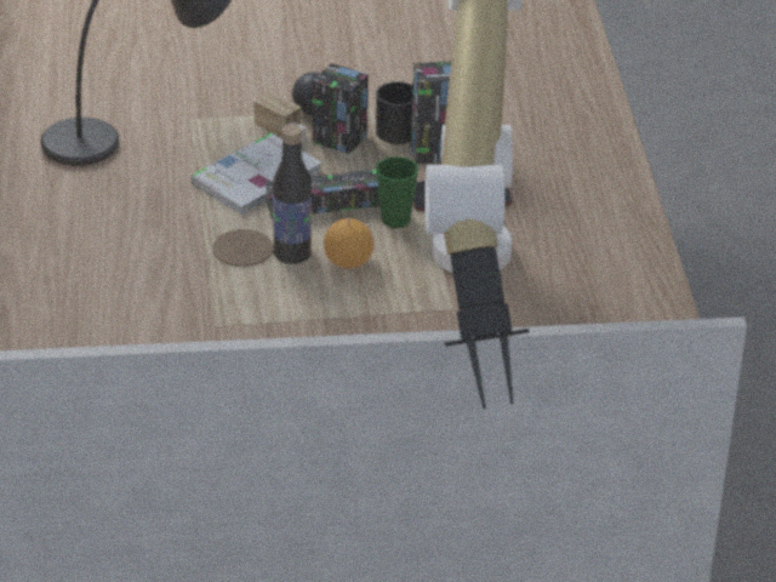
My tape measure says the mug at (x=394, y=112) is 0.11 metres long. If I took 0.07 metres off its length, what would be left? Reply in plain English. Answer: That would be 0.04 metres.
